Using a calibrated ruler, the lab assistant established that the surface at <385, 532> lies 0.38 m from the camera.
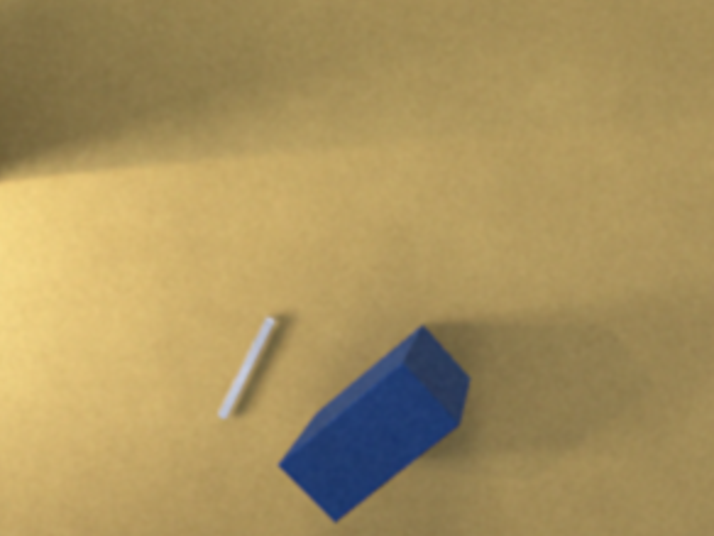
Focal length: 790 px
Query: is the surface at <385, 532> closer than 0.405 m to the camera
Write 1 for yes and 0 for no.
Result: 1
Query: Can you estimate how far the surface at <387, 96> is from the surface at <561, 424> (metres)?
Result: 0.163 m
